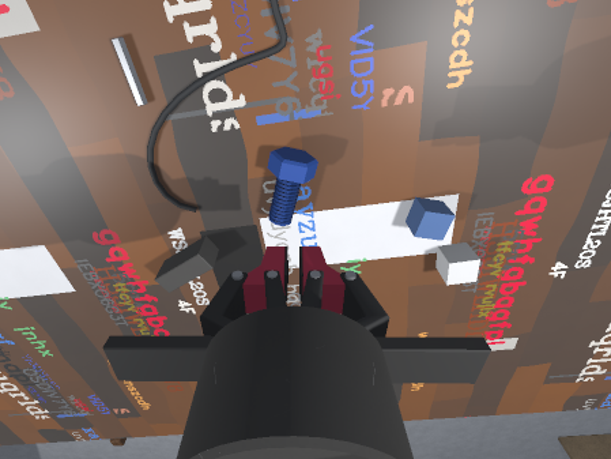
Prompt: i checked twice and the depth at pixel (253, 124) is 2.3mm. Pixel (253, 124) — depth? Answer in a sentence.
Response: About 231mm, going by the photo. Is 2.3mm a typo?

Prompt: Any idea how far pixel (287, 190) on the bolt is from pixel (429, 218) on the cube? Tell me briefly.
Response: Just about 113mm.

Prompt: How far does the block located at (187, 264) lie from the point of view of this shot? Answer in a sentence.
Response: I'd say 264mm.

